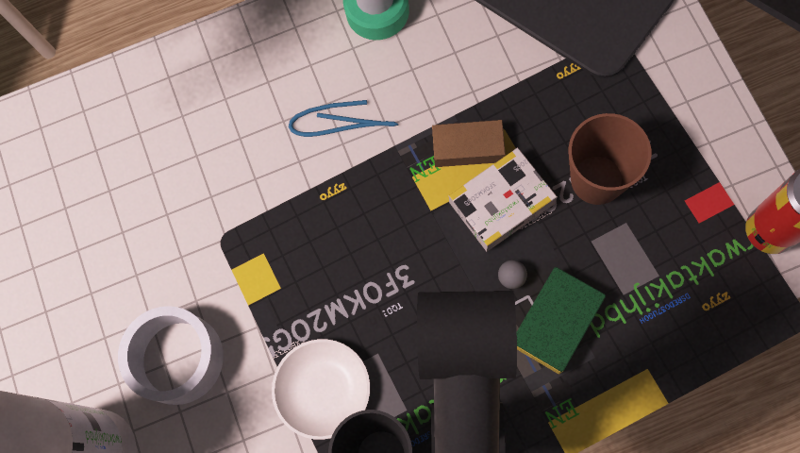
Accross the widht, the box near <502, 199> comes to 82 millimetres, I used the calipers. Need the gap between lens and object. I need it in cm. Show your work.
Real span ≈ 8.2 cm, as given
Edges: (466, 224), (538, 174)
Span in the image = √((538 − 466)² + (224 − 174)²) = 88 px
Focal length ≈ 890 px
Depth = focal length × real span / span in the image = 890 × 8.2 / 88 = 82.9 cm
